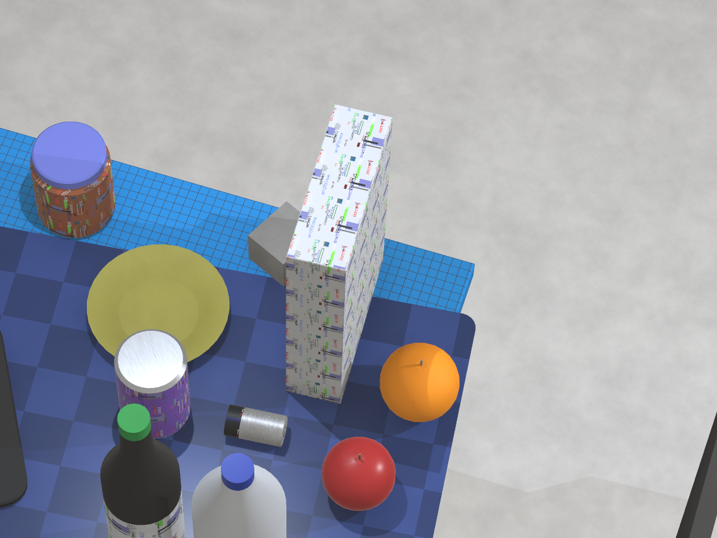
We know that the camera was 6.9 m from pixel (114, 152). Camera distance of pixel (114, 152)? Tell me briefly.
The camera is 6.9 m from pixel (114, 152).

